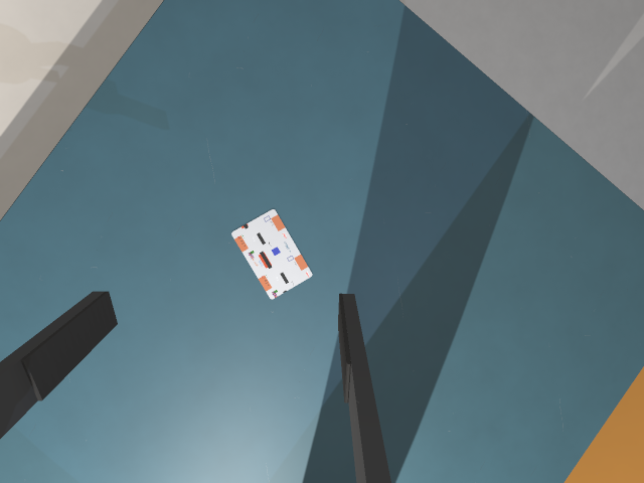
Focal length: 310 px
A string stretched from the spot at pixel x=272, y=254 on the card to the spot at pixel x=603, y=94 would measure 60.6 inches.
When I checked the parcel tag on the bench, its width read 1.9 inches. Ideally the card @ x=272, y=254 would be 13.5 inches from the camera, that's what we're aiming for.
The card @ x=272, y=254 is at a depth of 13.4 inches.
